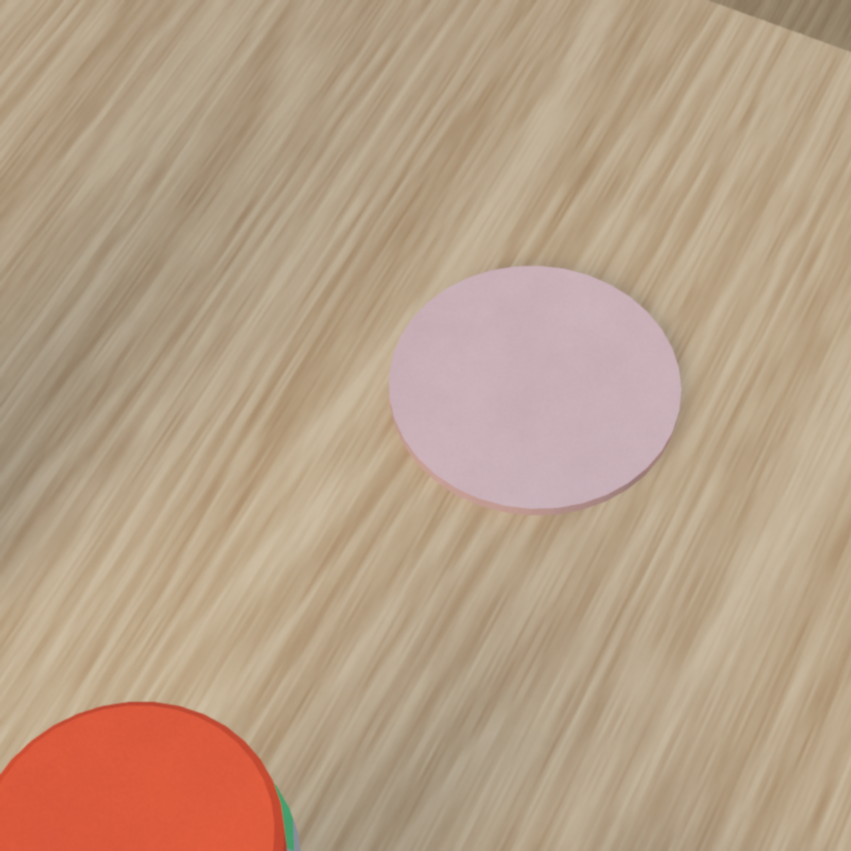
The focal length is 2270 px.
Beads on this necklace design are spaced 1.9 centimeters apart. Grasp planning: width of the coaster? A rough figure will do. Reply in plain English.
9 centimeters
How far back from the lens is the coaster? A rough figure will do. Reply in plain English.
Approximately 70 centimeters.
